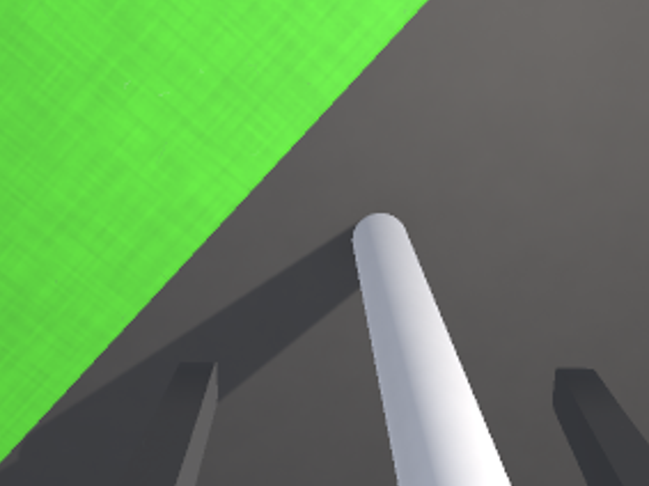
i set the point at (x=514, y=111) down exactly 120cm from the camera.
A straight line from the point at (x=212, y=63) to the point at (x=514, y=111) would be 92.6cm long.
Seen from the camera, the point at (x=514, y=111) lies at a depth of 120cm.
